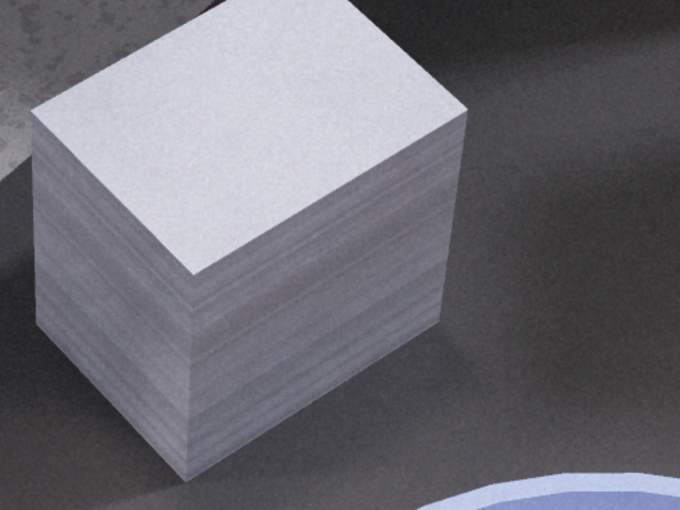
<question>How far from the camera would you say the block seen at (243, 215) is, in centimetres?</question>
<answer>43.2</answer>
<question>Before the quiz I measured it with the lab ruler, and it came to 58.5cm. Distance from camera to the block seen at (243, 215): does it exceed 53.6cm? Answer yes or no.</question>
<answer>Yes</answer>
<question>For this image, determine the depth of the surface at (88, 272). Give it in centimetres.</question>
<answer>61.5</answer>
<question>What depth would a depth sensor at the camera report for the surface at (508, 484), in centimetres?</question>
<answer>58.1</answer>
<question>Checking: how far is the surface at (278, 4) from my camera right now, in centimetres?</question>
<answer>61.9</answer>
